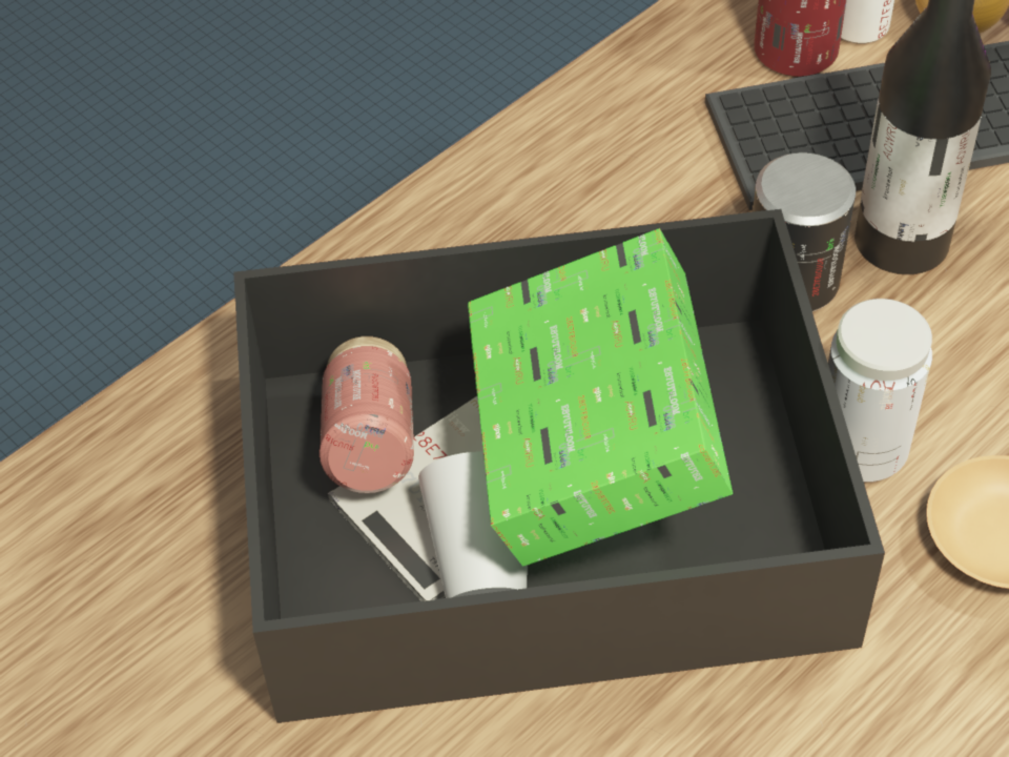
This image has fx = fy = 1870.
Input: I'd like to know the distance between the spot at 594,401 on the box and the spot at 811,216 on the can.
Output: 0.27m
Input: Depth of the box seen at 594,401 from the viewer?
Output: 1.22m
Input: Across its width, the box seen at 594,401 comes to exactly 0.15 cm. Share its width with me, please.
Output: I think there's been a mix-up: it looks like 0.15m, not 0.15 cm.
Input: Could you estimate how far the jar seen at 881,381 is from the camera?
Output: 1.27m
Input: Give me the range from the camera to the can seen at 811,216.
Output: 1.38m
